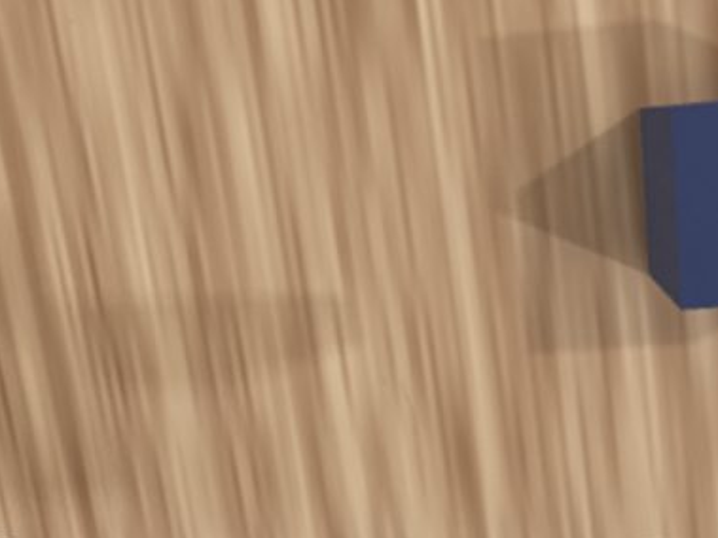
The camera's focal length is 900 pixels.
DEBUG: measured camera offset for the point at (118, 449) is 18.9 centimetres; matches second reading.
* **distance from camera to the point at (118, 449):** 18.9 centimetres
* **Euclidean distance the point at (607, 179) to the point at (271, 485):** 9 centimetres
